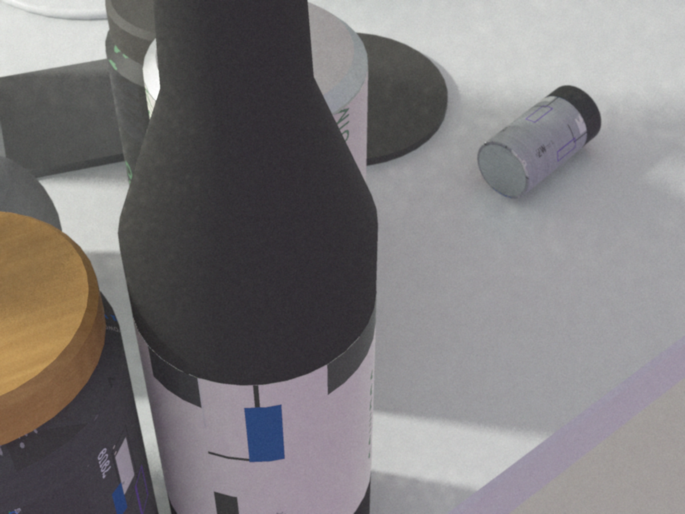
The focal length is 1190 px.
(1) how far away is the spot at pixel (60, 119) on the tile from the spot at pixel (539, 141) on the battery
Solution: ~20.3 cm
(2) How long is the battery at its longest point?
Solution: ~5.5 cm
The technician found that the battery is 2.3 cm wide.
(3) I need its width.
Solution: 2.3 cm
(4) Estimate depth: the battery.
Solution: ~42.8 cm
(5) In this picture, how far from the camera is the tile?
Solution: ~46.5 cm
